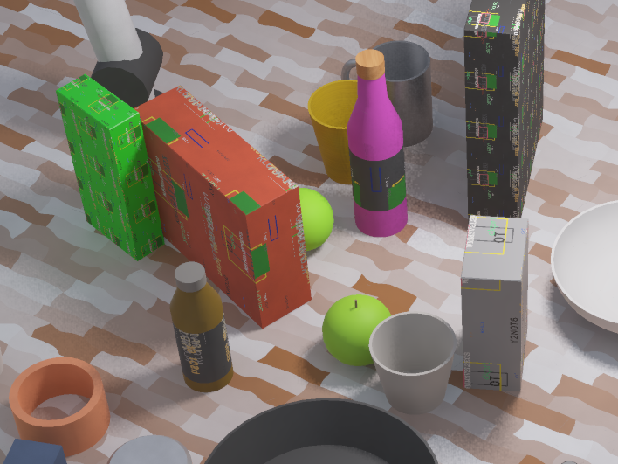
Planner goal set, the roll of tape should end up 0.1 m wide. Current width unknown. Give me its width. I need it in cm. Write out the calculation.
Depth ≈ 180.8 cm
Edge pixels: (14, 418), (104, 396)
Span in the image = √((104 - 14)² + (418 - 396)²) = 93 px
Focal length ≈ 1810 px
Actual span = depth × span in the image / focal length = 180.8 × 93 / 1810 = 9.3 cm
